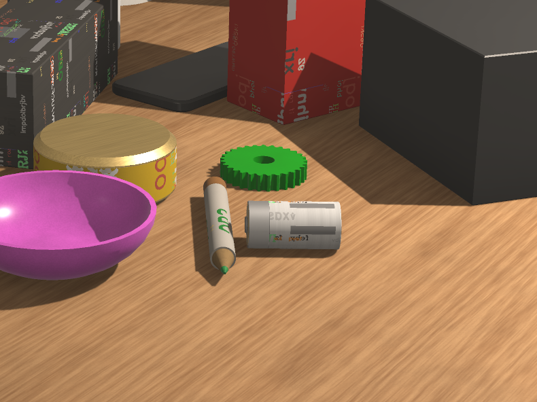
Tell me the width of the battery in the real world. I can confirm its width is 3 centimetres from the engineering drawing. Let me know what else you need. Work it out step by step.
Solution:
Real span: about 3.0 cm, as given
So the width is 3.0 cm.
